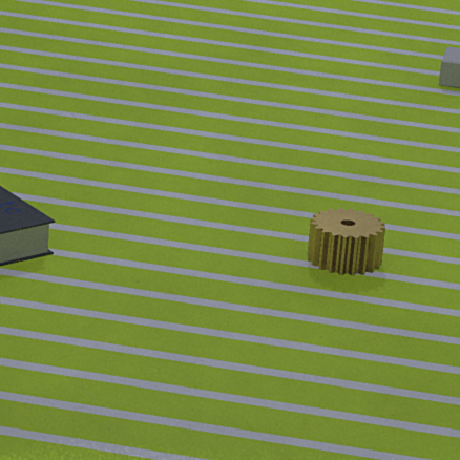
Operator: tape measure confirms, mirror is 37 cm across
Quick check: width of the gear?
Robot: 3.4 cm
